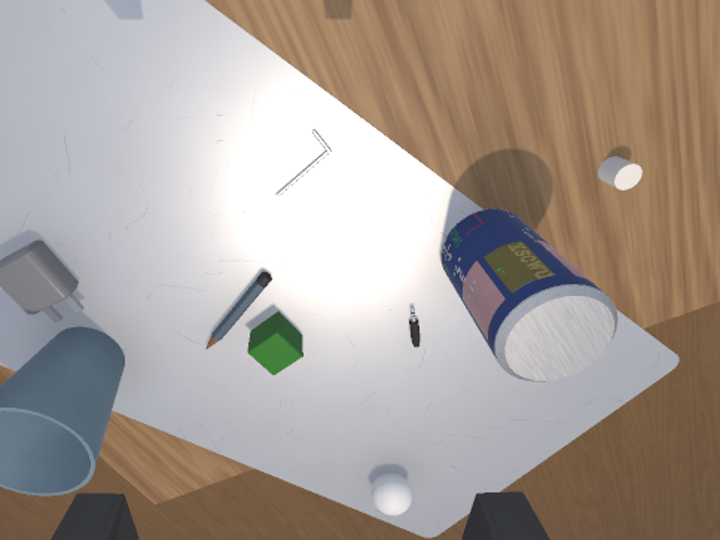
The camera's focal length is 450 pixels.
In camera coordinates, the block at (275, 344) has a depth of 34.8 cm.
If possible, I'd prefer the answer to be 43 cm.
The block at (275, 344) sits 34.8 cm from the camera.
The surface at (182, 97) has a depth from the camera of 29 cm.
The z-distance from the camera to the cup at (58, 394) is 27.8 cm.
